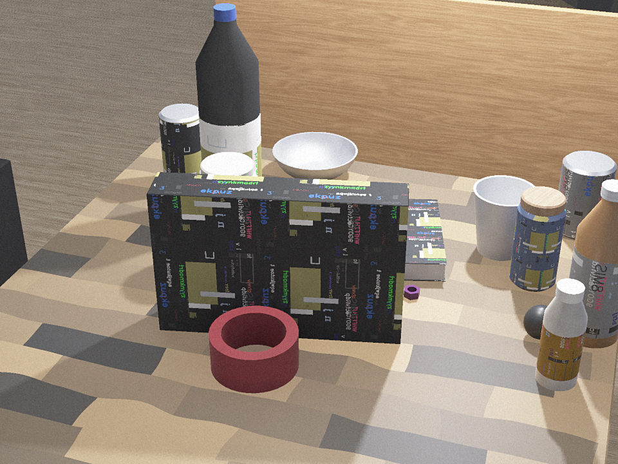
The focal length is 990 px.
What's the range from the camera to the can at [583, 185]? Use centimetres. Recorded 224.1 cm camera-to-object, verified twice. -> 224.1
